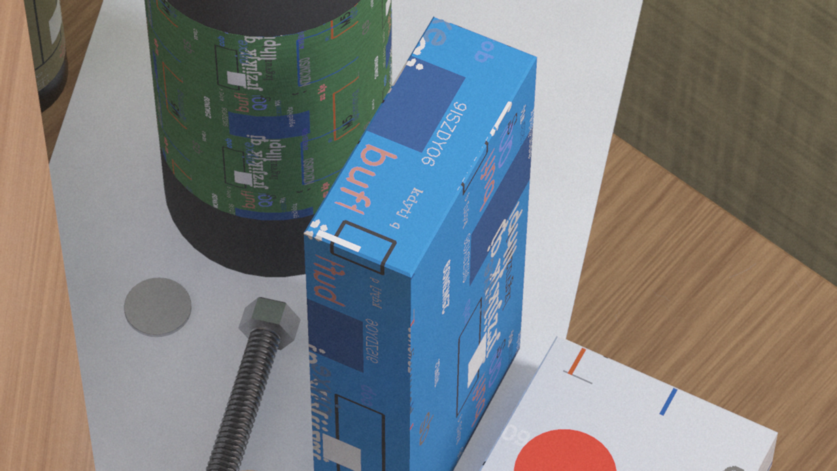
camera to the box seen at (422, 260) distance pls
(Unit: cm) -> 108.6 cm
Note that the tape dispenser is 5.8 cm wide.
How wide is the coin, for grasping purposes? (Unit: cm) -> 2.5 cm
